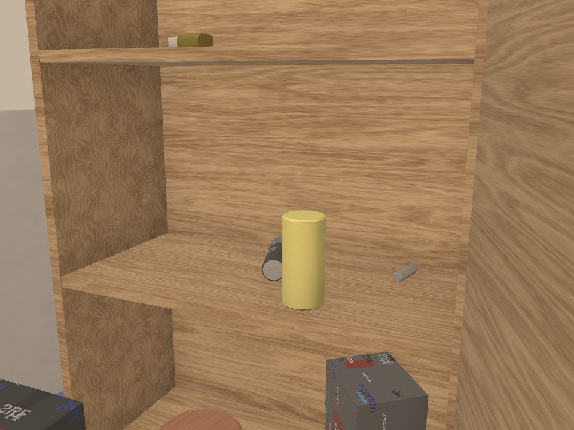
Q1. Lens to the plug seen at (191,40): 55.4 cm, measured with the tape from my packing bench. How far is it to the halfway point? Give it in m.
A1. 0.277 meters.

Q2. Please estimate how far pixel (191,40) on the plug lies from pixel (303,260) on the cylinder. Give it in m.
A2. 0.242 meters.

